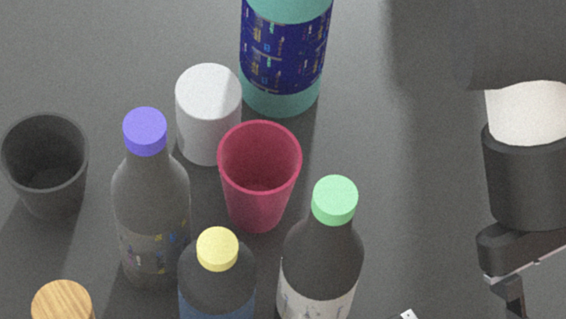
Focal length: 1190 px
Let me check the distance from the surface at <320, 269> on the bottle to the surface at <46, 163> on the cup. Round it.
0.31 m
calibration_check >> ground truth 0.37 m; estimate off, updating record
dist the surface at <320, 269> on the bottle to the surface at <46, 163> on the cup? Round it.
0.37 m
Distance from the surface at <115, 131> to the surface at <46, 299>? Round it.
0.23 m
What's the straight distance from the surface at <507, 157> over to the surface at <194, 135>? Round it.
0.37 m
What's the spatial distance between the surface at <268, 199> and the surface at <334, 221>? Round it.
0.2 m
